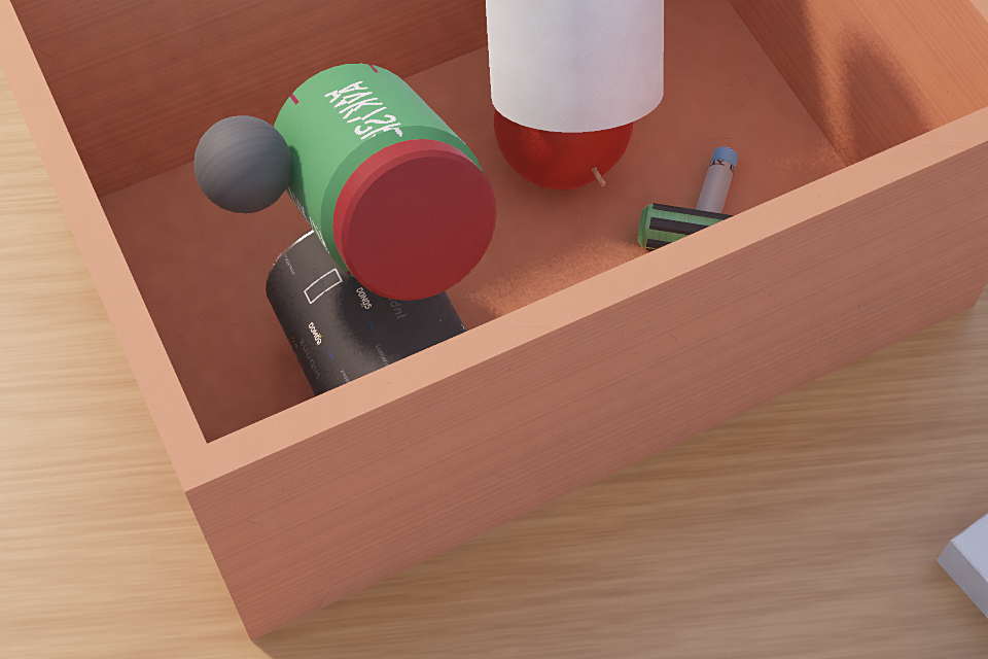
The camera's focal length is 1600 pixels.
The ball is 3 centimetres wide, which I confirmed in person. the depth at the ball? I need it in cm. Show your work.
Physical span = 3.0 cm (from the question)
Opposite edges: (193, 164), (291, 164)
Span in pixels = 291 − 193 = 98 px
Depth = focal length × physical span ÷ span in pixels = 1600 × 3.0 ÷ 98 = 49.0 cm
